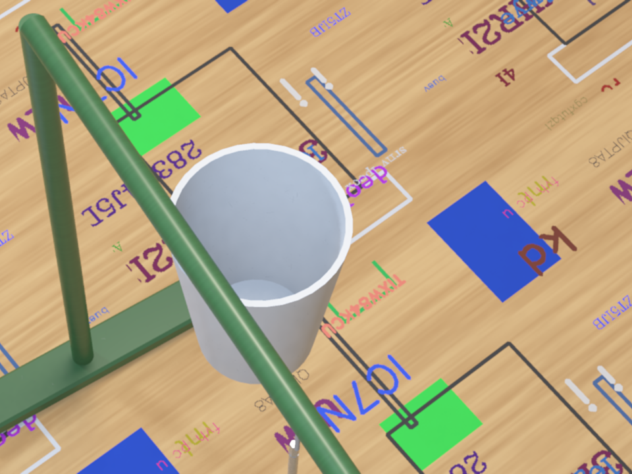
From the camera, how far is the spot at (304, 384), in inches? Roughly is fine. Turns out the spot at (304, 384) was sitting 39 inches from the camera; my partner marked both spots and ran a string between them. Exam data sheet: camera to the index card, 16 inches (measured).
39 inches.
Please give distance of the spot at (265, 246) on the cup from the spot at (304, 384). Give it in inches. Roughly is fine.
9 inches.
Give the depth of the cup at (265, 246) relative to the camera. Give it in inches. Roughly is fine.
30 inches.
